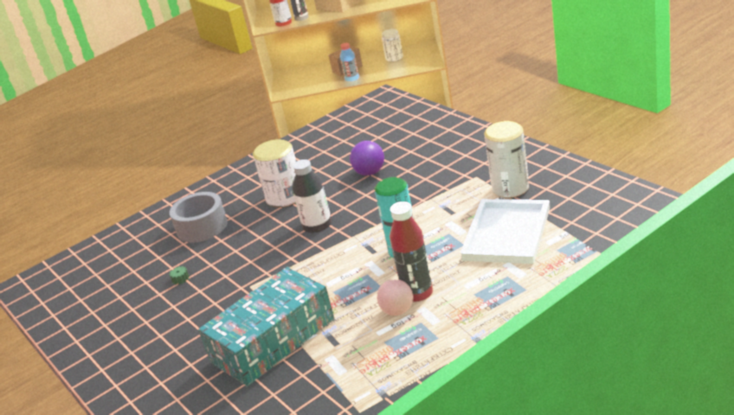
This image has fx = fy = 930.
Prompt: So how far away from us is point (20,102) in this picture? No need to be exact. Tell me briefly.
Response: About 4.4 meters from the camera.

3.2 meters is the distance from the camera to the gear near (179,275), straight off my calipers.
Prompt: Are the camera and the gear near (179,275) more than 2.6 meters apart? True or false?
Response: True

